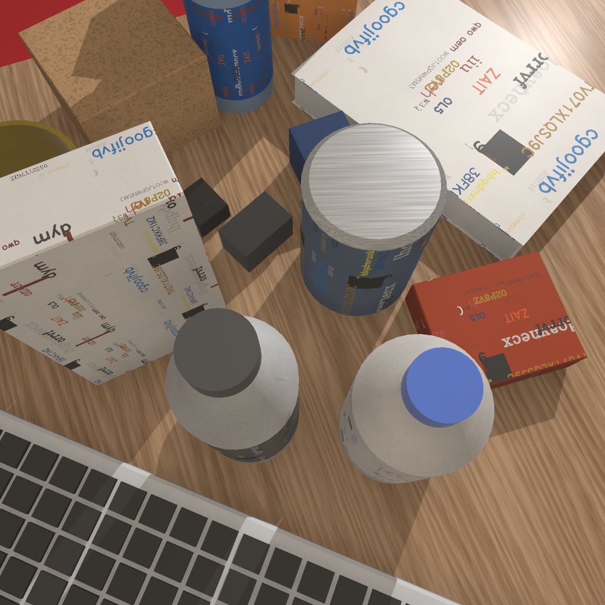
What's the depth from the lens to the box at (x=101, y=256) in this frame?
Depth: 22.5cm.
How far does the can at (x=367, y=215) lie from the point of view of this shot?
Roughly 27.2cm.
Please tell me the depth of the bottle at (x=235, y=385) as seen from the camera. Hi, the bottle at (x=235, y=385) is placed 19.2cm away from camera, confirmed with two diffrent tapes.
I'll go with the given 19.2cm.
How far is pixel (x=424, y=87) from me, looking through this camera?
39.6cm.
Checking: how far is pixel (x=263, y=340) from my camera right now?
The camera is 22.6cm from pixel (x=263, y=340).
